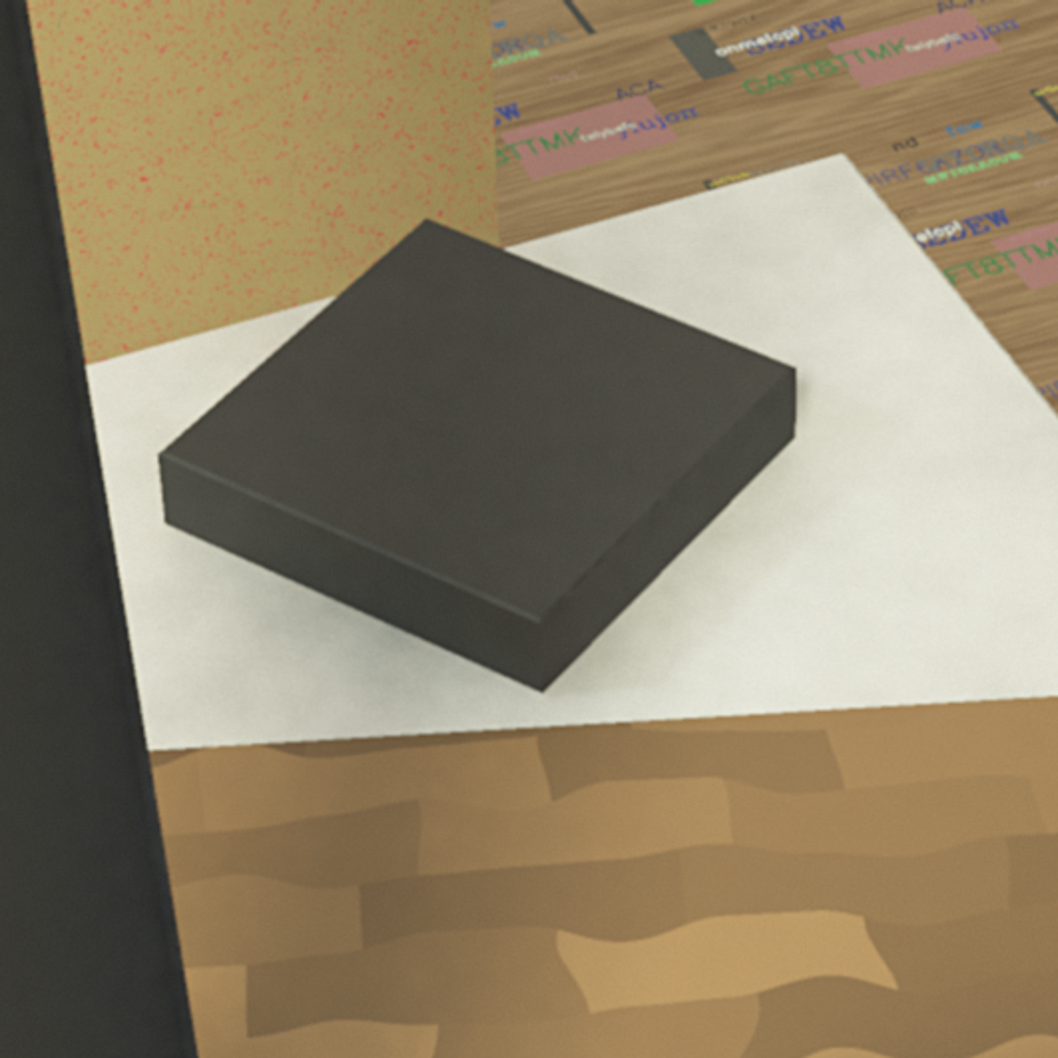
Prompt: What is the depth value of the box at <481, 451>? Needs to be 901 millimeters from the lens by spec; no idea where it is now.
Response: 1009 millimeters.

